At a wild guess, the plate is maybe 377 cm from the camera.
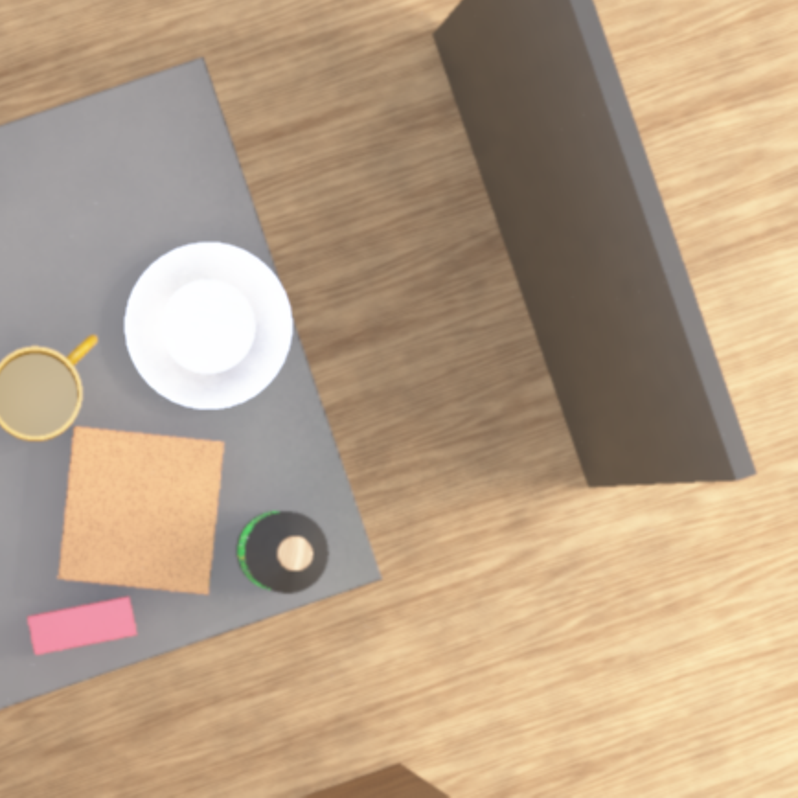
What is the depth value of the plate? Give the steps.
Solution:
Physical span: about 15.6 cm
Endpoints: (127, 325), (289, 325)
Apparent span = 289 - 127 = 162 px
Focal length: about 4240 px
Distance from the camera = focal length * physical span / apparent span = 4240 * 15.6 / 162 = 408.3 cm
